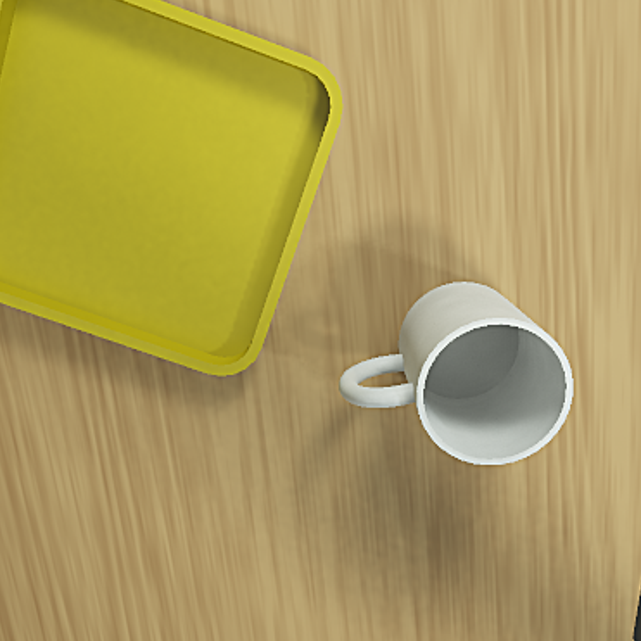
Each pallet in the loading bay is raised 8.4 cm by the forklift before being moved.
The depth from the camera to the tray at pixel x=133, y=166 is 41.9 cm.
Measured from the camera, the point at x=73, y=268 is 43.2 cm away.
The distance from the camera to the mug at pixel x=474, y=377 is 44.3 cm.
